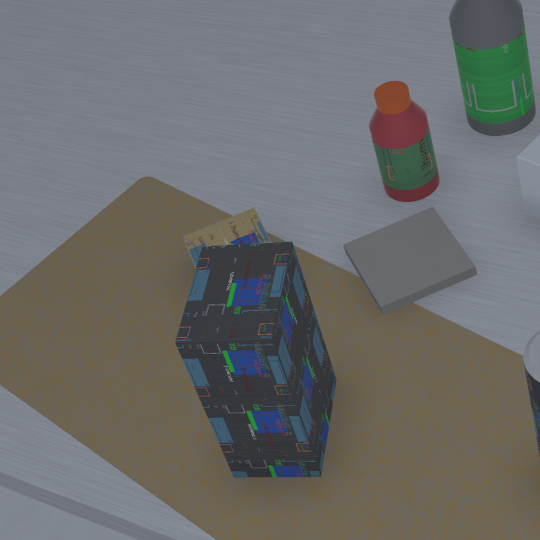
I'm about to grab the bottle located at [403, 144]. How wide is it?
Around 1.9in.
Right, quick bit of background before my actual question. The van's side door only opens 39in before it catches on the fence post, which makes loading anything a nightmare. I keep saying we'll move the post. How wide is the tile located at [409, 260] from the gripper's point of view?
Around 3.4in.
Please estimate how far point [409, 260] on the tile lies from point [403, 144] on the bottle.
Around 4in.
